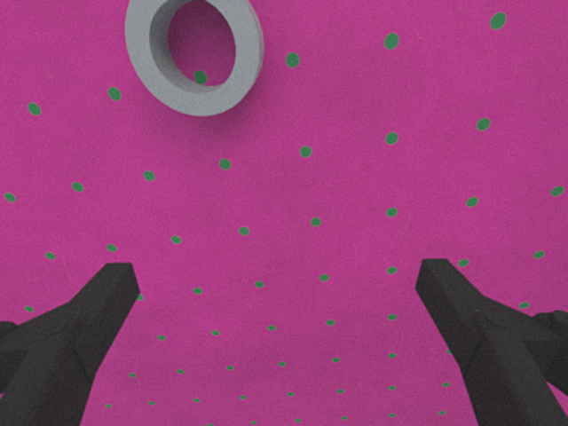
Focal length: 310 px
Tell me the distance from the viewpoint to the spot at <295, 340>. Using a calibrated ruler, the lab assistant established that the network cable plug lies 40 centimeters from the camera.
It's 22.5 centimeters away.
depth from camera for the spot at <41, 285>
Looks like 20.6 centimeters.
